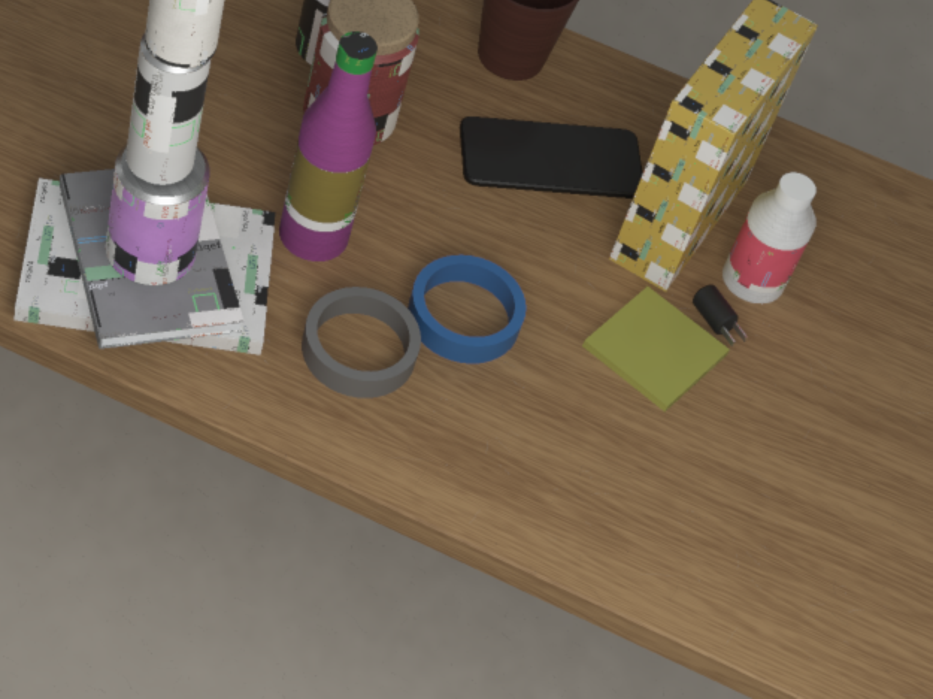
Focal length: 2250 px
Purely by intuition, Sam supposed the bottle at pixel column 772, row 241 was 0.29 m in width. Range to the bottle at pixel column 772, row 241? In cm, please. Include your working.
Real size ~ 5.3 cm
Edge pixels: (743, 222), (802, 251)
Apparent size = sqrt((802 - 743)**2 + (251 - 222)**2) = 66 px
Distance from the camera = focal length * real size / apparent size = 2250 * 5.3 / 66 = 180.7 cm
